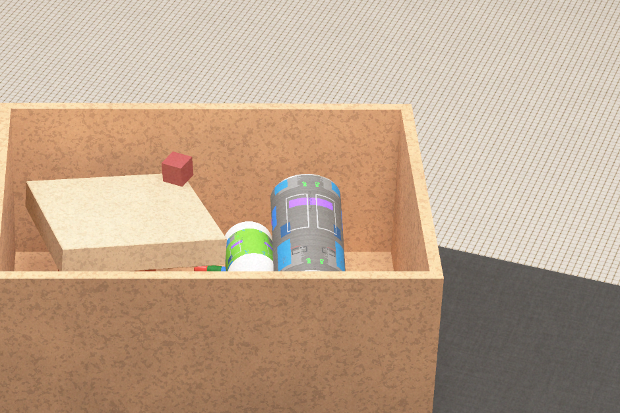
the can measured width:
0.06 m
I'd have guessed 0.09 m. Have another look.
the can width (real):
0.06 m
